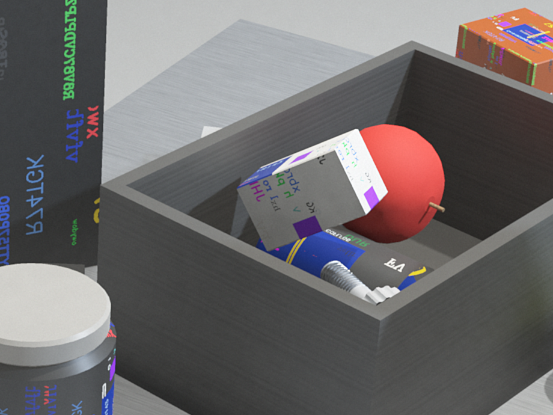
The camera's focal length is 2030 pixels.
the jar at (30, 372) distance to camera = 103 centimetres
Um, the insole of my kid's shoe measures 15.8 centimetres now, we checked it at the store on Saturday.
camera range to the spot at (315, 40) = 164.6 centimetres
